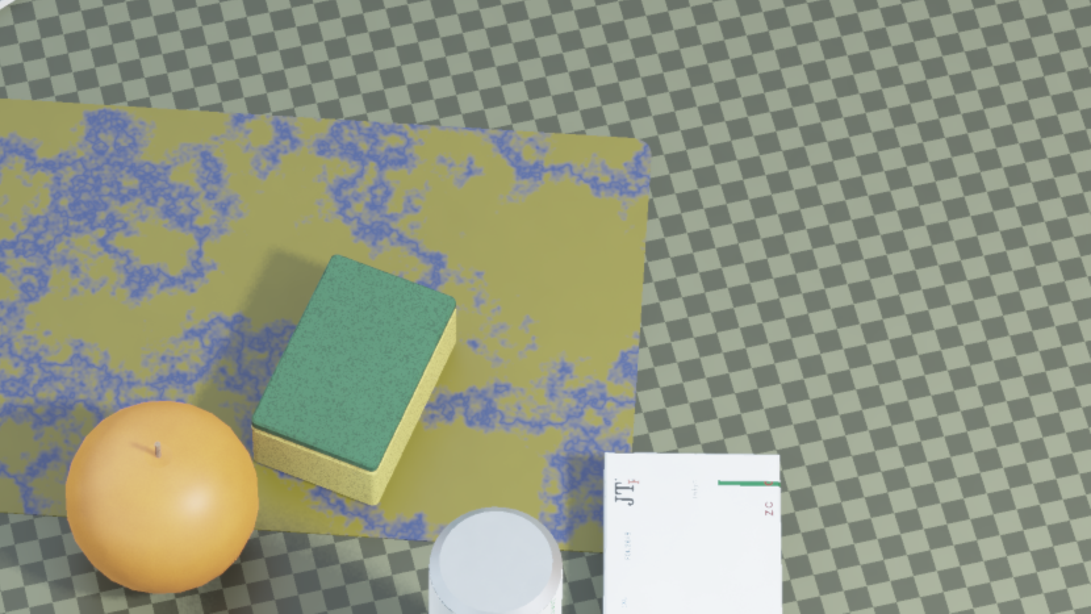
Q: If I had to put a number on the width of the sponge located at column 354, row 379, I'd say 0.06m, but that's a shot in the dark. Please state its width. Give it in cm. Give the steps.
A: Depth ≈ 267.5 cm
Endpoints: (287, 346), (421, 411)
Apparent size = √((421 − 287)² + (411 − 346)²) = 149 px
Focal length ≈ 6320 px
Actual size = depth × apparent size ÷ focal length = 267.5 × 149 ÷ 6320 = 6.3 cm
